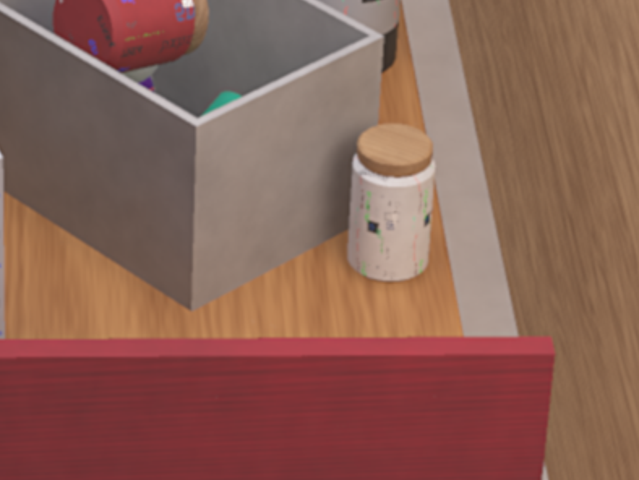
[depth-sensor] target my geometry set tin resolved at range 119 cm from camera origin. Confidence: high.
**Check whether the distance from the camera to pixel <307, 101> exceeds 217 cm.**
yes

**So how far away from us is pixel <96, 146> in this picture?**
~258 cm

